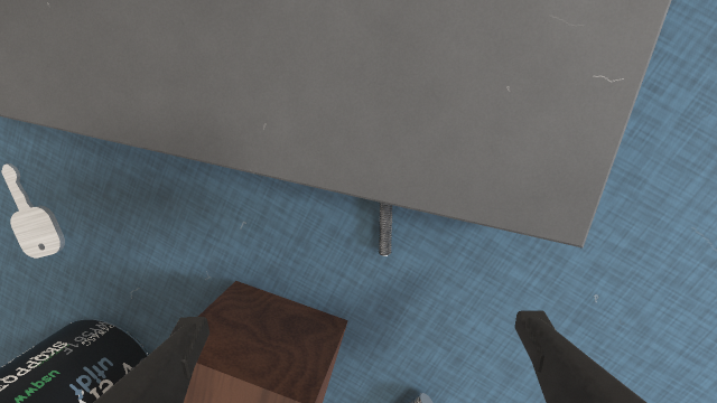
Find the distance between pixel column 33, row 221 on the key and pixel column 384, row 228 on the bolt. 18.6 centimetres
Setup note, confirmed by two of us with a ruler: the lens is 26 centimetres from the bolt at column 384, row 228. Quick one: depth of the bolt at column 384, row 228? 26 centimetres
